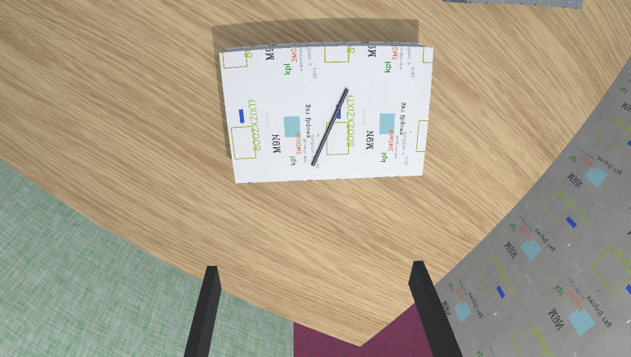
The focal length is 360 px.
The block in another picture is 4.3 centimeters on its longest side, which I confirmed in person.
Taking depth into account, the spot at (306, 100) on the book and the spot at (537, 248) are 55.1 centimeters apart.
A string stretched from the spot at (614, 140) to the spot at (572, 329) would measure 36.2 centimeters.
